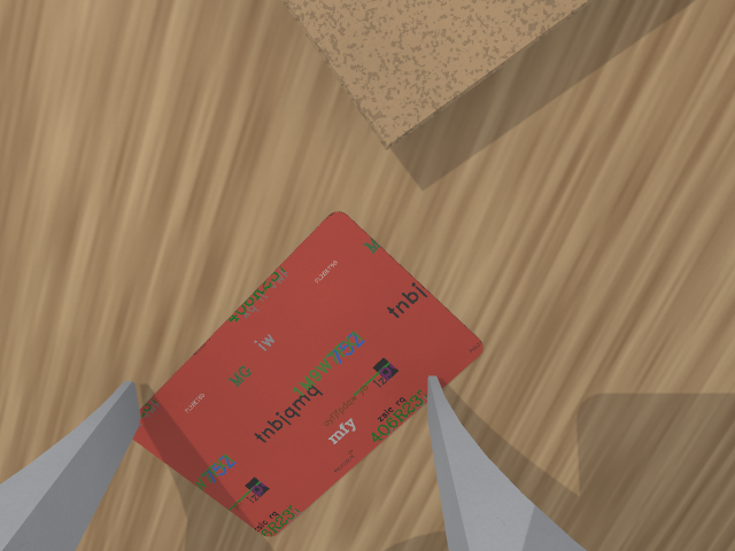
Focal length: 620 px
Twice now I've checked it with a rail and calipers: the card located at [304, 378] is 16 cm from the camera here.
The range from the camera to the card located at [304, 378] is 16 cm.
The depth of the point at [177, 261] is 15 cm.
